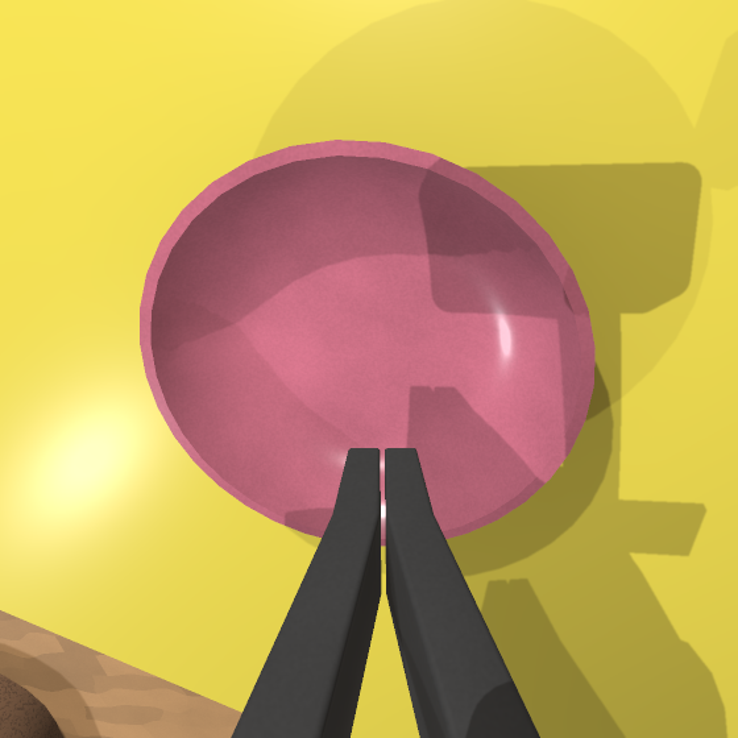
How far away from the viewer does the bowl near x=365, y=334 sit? 15.8 cm
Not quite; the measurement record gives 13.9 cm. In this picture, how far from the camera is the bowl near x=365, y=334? 13.9 cm
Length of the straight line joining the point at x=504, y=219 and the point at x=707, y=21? 4.8 cm
